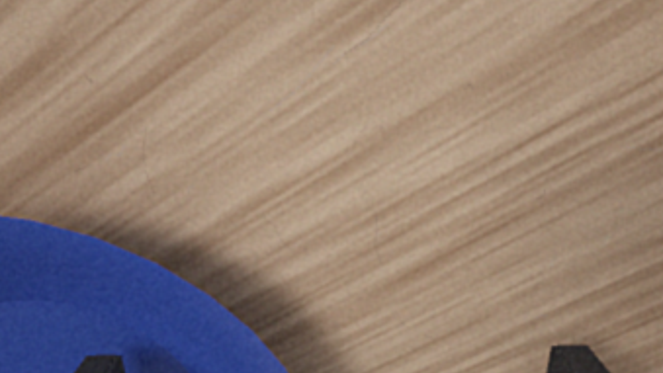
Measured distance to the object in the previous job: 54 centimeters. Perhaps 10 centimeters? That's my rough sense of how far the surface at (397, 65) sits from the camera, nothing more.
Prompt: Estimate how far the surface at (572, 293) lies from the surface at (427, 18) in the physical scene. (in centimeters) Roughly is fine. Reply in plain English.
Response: The distance is about 8 centimeters.

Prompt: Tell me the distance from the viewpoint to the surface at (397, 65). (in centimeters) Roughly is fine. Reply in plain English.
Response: 9 centimeters from the camera.

